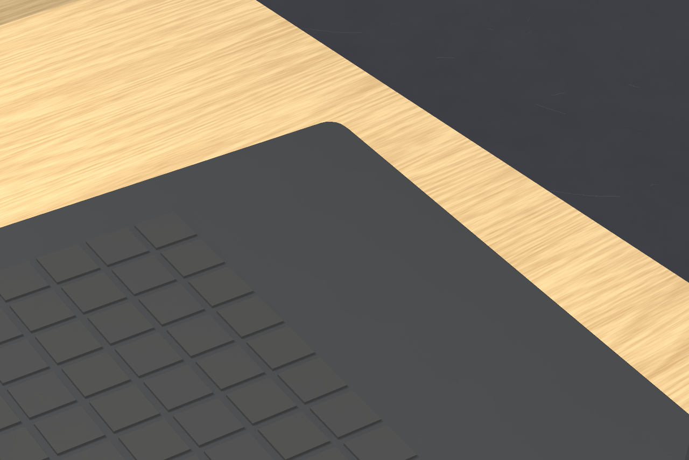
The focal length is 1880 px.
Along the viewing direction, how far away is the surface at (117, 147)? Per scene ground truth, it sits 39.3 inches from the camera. Based on your figure, 39.3 inches.
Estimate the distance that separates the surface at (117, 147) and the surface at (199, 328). It comes to 7.3 inches.
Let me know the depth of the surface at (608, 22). The camera is 112.2 inches from the surface at (608, 22).
